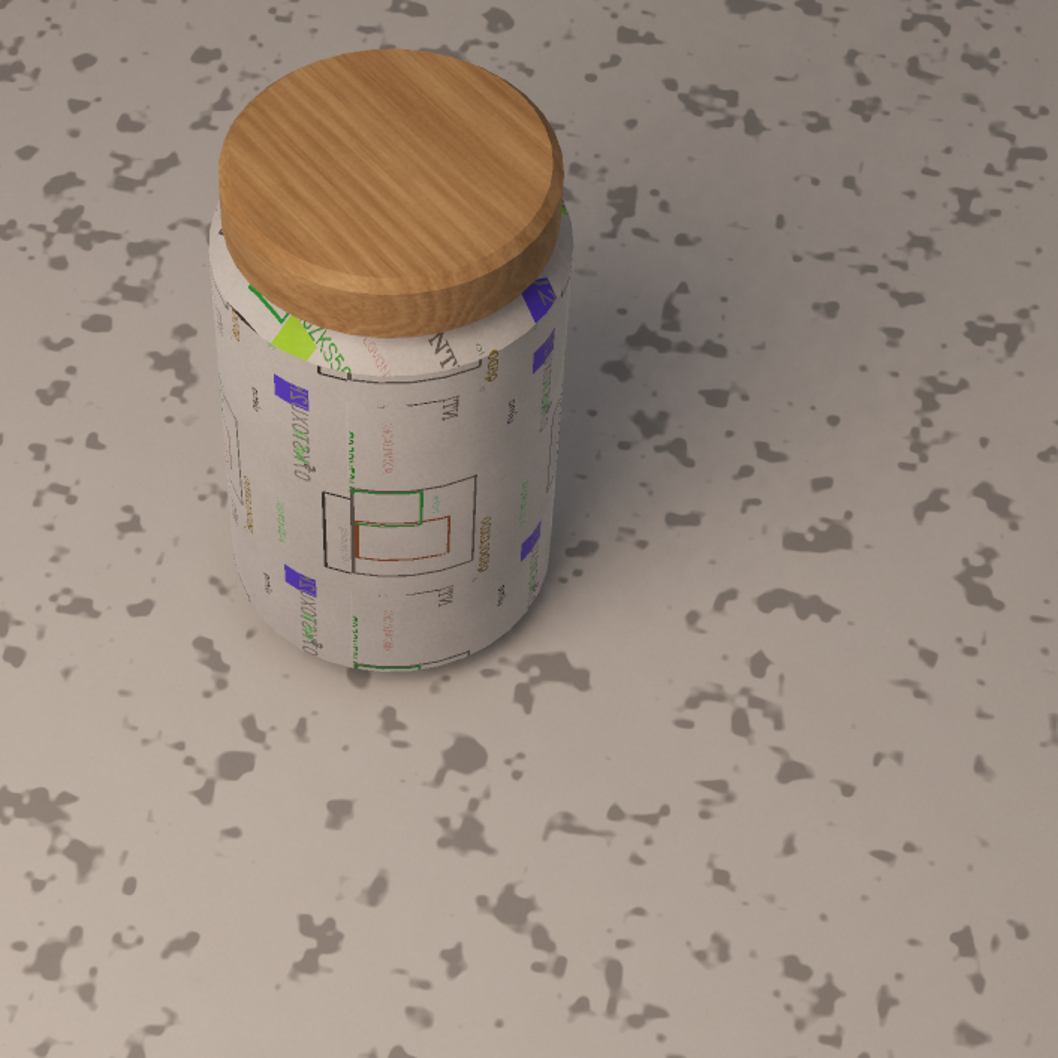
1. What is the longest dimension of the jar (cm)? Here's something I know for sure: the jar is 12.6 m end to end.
Roughly 12.6 centimeters. The 12.6 m figure must have the wrong number or unit.
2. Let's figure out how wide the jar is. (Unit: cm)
Looks like 6.4 centimeters.
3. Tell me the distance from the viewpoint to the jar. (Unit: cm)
Close to 45.7 centimeters.
